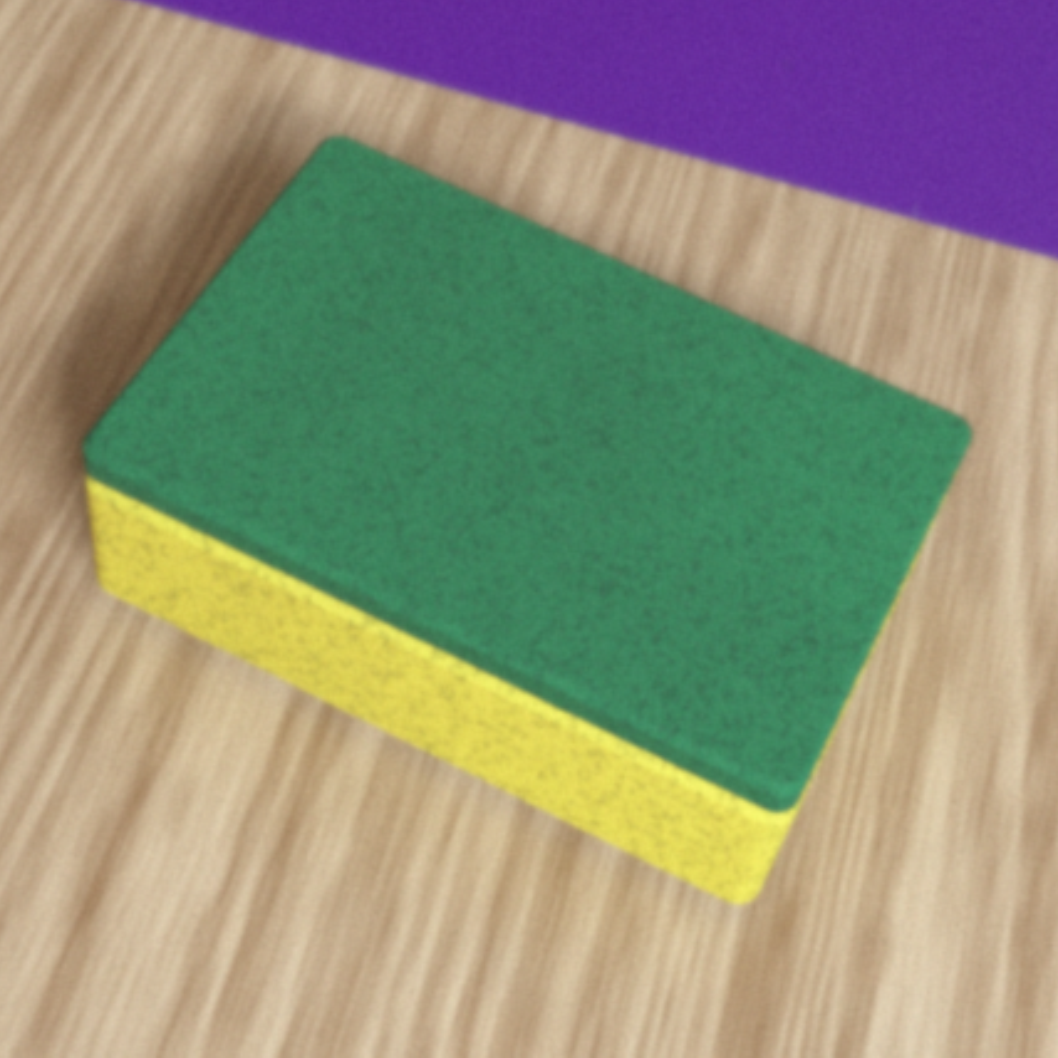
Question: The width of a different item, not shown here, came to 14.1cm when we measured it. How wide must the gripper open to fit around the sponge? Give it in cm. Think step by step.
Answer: Depth ≈ 27.3 cm
Edges: (389, 729), (621, 263)
Span in pixels = √((621 − 389)² + (729 − 263)²) = 521 px
Focal length ≈ 2220 px
True span = depth × span in pixels ÷ focal length = 27.3 × 521 ÷ 2220 = 6.4 cm
